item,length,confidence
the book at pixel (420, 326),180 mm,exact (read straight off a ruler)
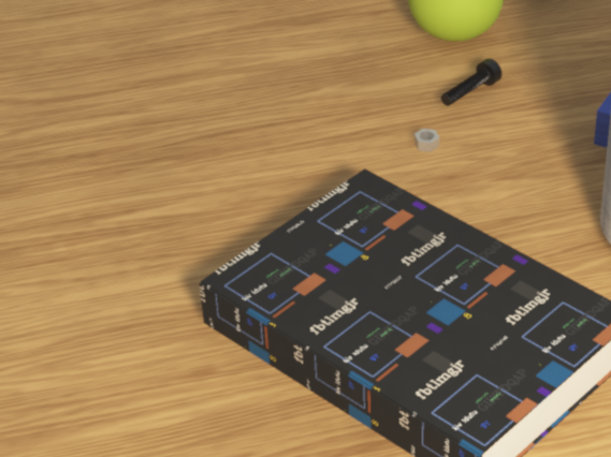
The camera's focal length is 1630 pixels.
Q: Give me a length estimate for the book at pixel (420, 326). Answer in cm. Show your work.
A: Actual size = 18.0 cm (from the question)
There's nothing to calculate: the length is 18.0 cm.
